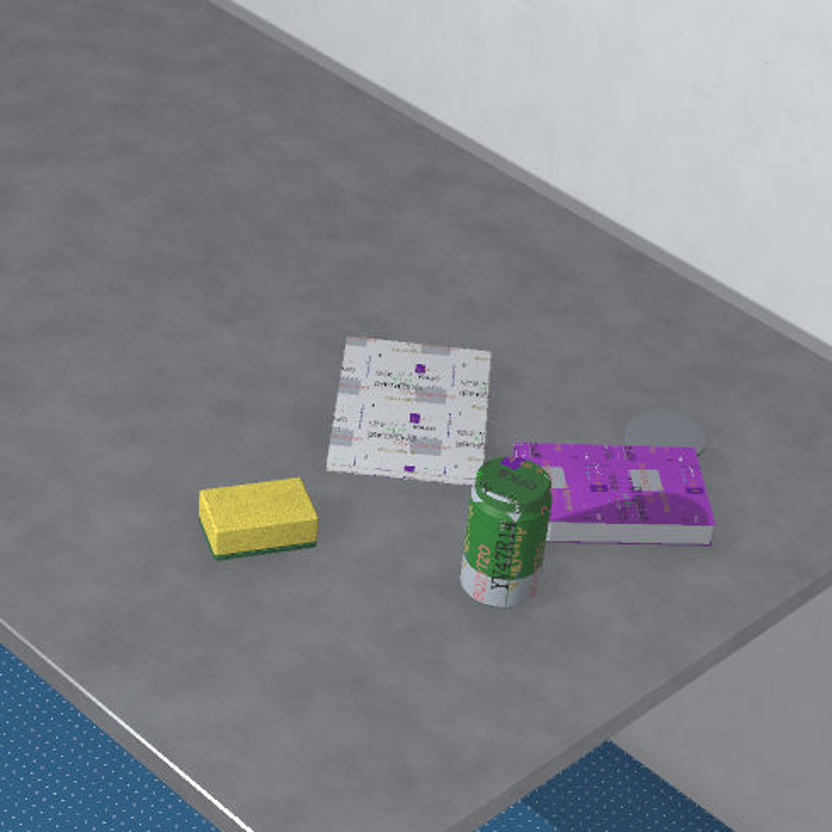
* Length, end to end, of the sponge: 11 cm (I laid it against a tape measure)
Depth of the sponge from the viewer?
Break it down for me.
Actual span = 11.0 cm (given)
Edge pixels: (202, 526), (314, 510)
Apparent span = √((314 − 202)² + (526 − 510)²) = 113 px
Focal length ≈ 2200 px
Depth = focal length × actual span / apparent span = 2200 × 11.0 / 113 = 214.2 cm
